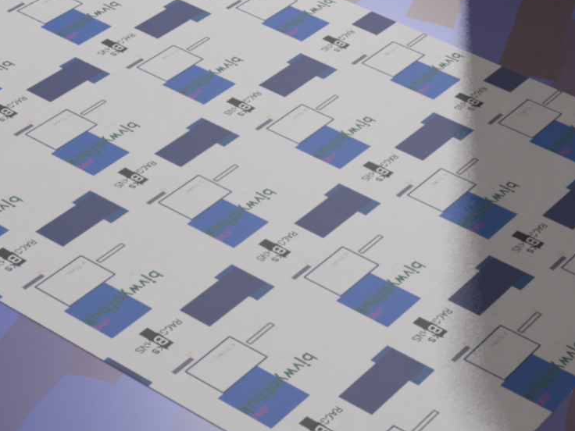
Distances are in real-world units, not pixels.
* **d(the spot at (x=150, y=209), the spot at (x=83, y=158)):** 3 centimetres
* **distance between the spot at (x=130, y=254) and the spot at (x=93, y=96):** 9 centimetres
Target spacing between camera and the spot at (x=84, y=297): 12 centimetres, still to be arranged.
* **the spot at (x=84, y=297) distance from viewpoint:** 52 centimetres
